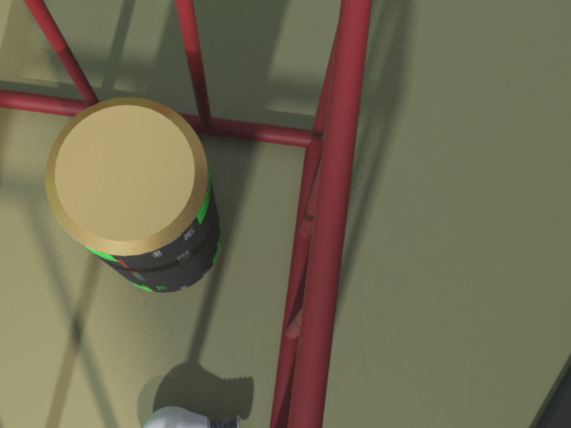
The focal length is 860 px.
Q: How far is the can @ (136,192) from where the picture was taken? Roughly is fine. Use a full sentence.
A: The distance from the camera to the can @ (136,192) is 27 cm.
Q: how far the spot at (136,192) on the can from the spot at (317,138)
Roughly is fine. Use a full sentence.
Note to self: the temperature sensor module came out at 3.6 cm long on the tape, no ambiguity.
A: Between the spot at (136,192) on the can and the spot at (317,138), the distance is 14 cm.
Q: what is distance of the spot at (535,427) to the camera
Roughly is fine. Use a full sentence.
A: In camera coordinates, the spot at (535,427) has a depth of 39 cm.
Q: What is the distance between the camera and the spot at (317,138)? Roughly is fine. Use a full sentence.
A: The camera is separated from the spot at (317,138) by 40 cm.
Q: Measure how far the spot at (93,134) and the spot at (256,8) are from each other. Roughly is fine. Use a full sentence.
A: A string stretched from the spot at (93,134) to the spot at (256,8) would measure 18 cm.
